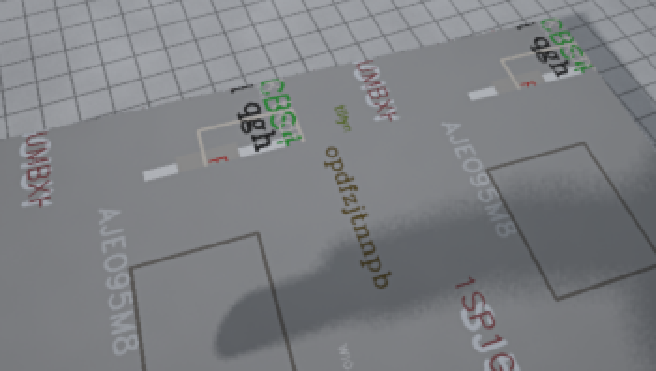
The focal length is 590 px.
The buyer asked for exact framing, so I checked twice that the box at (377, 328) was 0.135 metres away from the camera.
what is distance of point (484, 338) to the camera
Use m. Approx. 0.135 metres.
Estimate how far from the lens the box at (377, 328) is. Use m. 0.135 metres.
